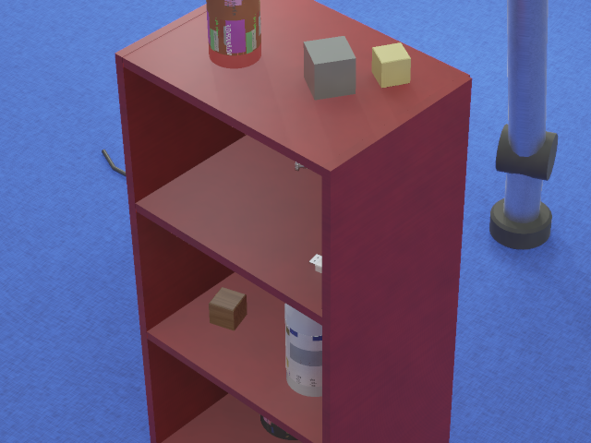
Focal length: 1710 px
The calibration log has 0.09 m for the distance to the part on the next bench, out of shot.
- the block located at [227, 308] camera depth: 1.88 m
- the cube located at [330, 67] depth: 1.6 m
